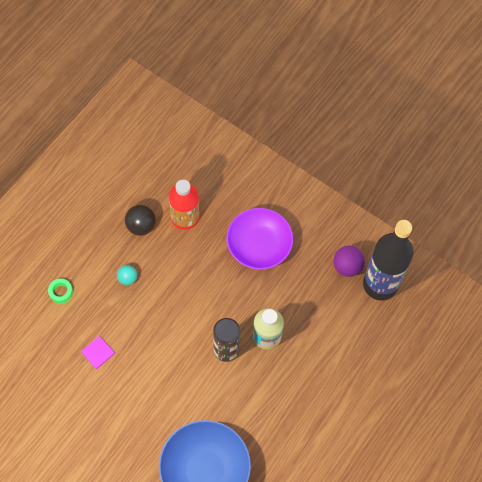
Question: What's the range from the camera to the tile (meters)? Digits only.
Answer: 2.11

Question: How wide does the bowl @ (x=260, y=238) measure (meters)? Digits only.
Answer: 0.14

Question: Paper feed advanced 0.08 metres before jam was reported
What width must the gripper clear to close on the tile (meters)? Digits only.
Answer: 0.05

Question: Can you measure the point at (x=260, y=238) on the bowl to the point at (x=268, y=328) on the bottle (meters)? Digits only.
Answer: 0.26

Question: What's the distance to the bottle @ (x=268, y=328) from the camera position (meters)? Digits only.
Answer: 2.03

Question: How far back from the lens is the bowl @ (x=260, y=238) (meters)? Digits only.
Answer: 2.22

